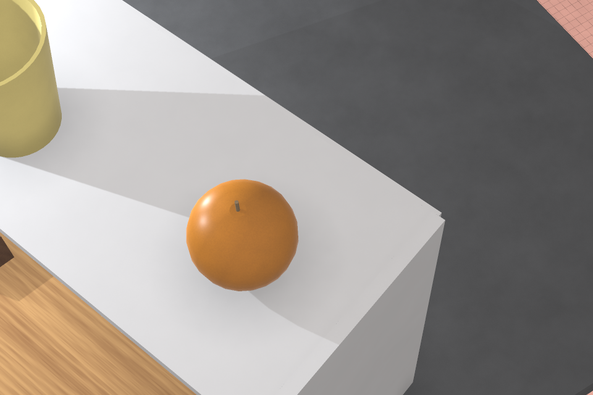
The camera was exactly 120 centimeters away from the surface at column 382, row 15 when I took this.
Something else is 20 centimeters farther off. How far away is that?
140 centimeters

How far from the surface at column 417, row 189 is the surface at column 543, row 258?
~15.3 centimeters

